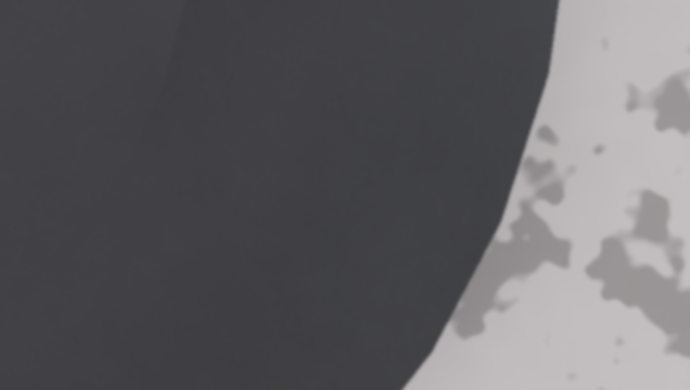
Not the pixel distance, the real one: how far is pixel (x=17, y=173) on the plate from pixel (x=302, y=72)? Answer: ~5 cm
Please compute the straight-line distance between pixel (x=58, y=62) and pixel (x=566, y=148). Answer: ~8.4 cm
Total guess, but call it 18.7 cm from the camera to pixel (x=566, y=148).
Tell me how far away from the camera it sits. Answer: ~19.4 cm
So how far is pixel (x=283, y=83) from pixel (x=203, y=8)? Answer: ~1.8 cm
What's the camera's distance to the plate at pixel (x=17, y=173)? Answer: ~18.9 cm
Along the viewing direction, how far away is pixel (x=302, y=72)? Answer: ~18 cm
